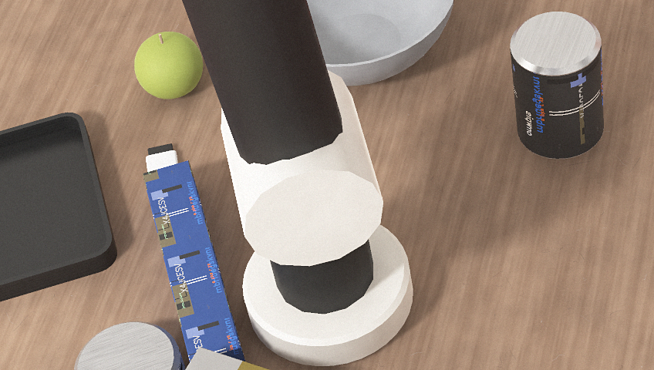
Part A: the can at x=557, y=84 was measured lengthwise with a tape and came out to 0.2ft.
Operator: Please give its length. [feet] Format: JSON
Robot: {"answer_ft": 0.2}
